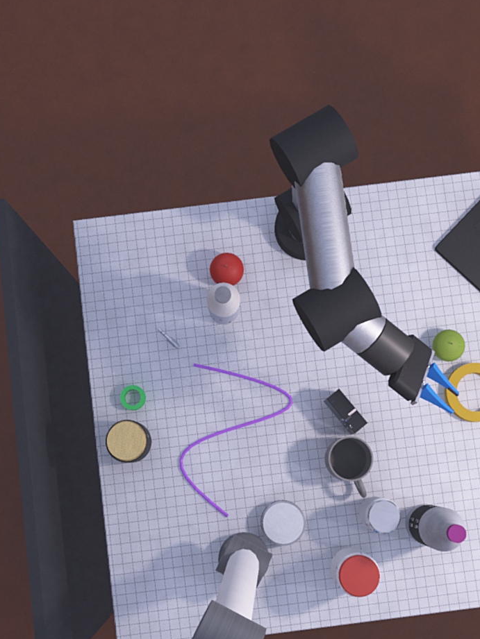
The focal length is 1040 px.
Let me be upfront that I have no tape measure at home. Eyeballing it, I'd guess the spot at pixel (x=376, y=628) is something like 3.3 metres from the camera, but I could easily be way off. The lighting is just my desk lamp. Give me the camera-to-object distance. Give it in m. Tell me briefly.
The spot at pixel (x=376, y=628) sits 2.76 metres from the camera.

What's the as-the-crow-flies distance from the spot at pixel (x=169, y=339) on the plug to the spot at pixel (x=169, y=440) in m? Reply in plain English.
Straight-line distance, the spot at pixel (x=169, y=339) on the plug to the spot at pixel (x=169, y=440): 0.2 metres.

